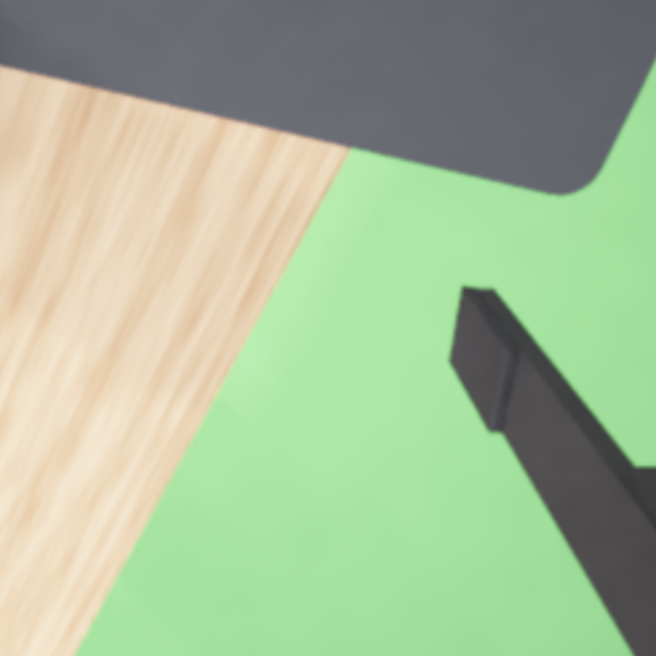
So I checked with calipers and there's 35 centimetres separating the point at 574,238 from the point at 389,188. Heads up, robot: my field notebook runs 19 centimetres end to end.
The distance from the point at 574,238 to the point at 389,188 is 35 centimetres.
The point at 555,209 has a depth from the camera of 137 centimetres.
